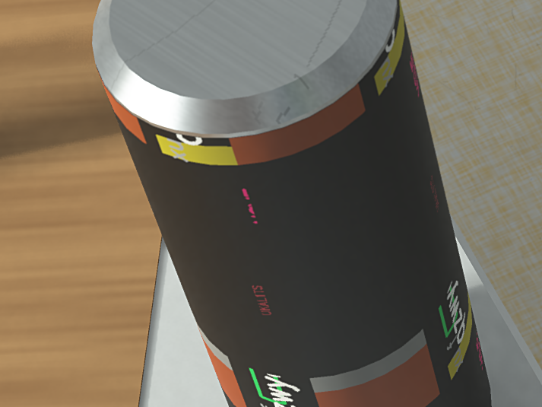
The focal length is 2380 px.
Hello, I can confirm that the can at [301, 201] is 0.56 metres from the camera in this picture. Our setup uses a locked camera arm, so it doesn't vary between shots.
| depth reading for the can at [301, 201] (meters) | 0.56 |
